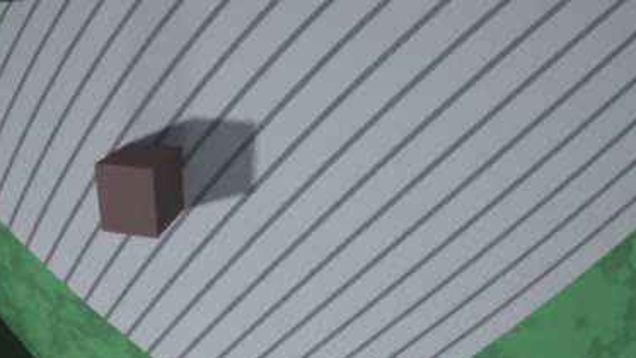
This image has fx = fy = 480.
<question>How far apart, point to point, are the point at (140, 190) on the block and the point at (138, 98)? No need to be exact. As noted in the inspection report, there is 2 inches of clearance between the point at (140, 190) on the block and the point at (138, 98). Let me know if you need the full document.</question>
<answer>No need to estimate: it's 2 inches.</answer>
